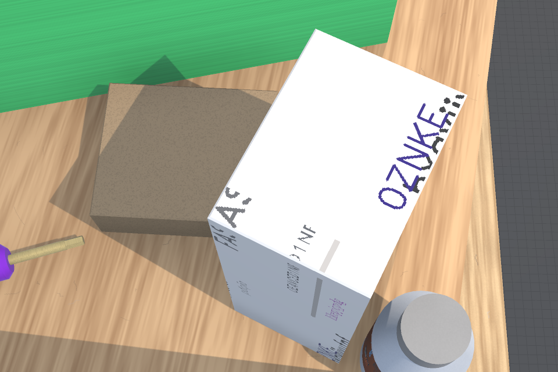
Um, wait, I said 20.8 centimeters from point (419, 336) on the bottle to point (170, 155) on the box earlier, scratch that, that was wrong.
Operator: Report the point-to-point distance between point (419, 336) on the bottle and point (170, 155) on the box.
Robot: 17.8 centimeters.
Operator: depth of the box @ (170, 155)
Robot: 43.2 centimeters.
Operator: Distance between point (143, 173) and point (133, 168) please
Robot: 0.6 centimeters.
